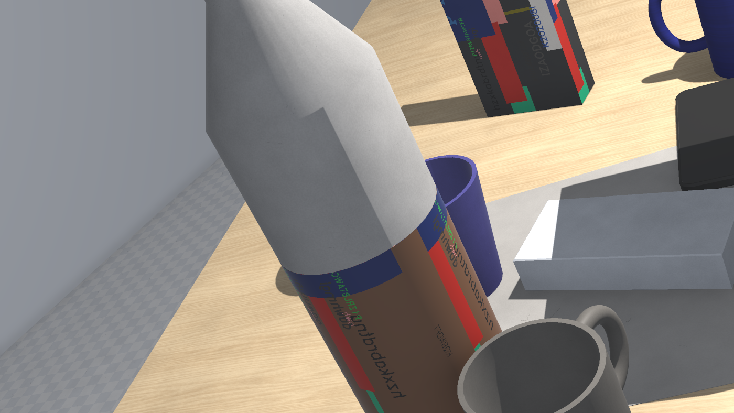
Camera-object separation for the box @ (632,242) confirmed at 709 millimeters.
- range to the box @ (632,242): 709 millimeters
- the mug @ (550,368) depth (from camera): 591 millimeters
